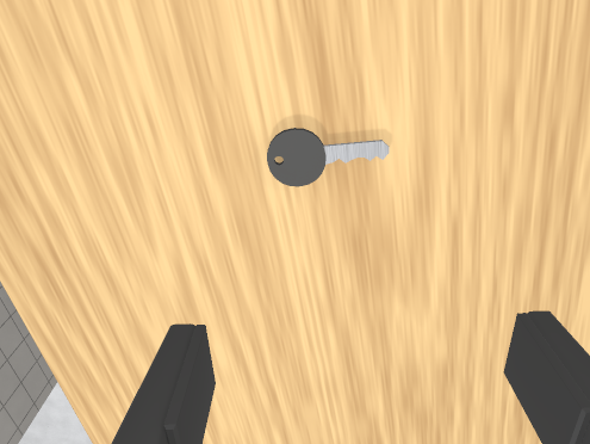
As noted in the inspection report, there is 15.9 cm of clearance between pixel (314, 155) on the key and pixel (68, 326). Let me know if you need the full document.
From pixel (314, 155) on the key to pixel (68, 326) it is 15.9 cm.
